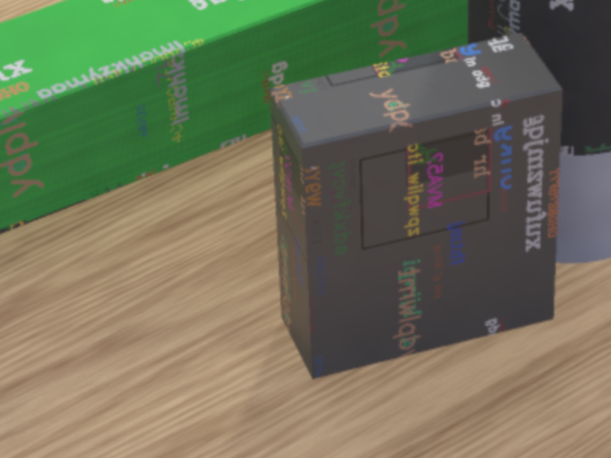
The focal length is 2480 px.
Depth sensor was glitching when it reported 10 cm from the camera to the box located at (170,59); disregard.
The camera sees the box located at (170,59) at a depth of 75 cm.
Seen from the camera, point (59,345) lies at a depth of 71 cm.
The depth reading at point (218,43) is 76 cm.
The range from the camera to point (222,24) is 76 cm.
